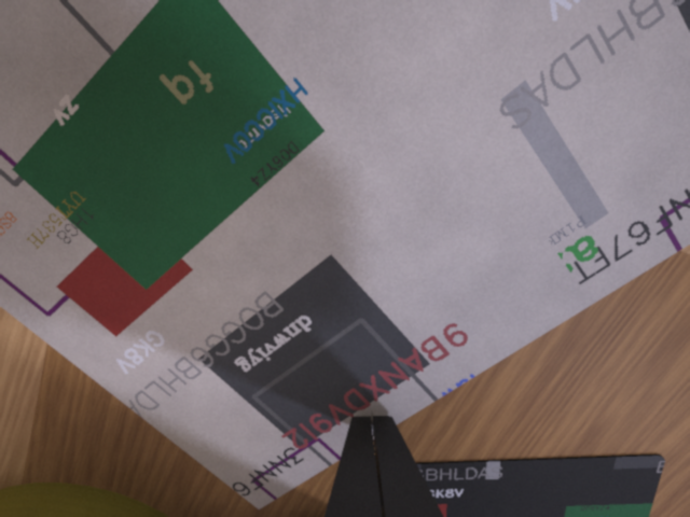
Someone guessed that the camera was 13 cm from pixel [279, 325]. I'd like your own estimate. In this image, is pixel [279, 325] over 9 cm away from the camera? yes
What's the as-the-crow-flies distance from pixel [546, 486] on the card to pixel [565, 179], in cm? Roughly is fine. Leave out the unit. 11
